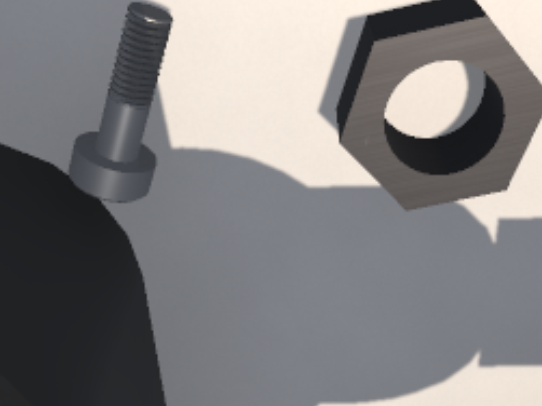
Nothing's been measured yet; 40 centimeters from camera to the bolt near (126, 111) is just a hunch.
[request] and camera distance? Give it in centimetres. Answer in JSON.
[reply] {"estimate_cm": 14}
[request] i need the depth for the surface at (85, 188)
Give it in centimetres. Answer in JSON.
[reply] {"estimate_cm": 14}
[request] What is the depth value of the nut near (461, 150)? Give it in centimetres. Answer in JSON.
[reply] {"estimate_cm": 14}
